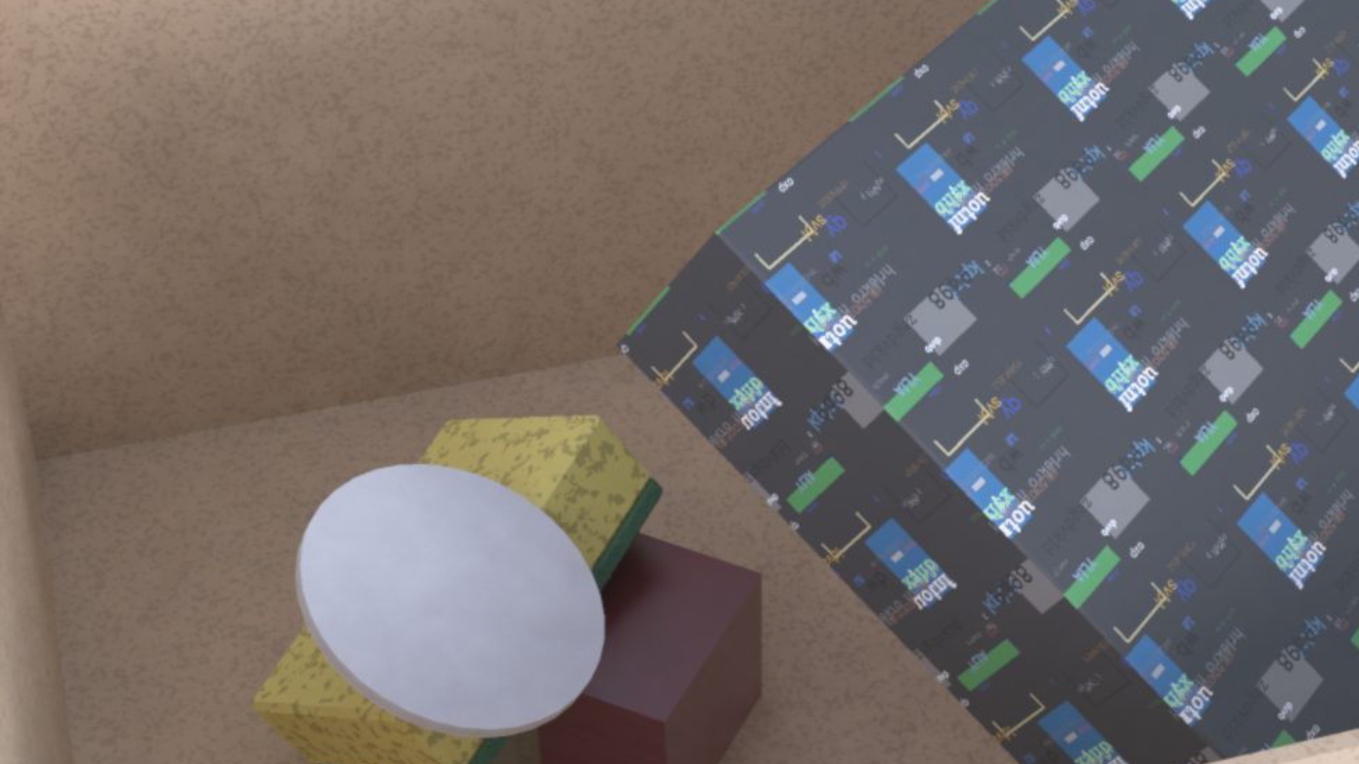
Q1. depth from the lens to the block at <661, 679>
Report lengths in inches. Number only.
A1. 32.7

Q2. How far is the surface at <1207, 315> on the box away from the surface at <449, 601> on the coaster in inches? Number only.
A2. 8.7

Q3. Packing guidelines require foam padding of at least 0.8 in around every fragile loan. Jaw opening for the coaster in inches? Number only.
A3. 3.4

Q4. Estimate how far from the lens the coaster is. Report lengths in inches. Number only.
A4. 30.9

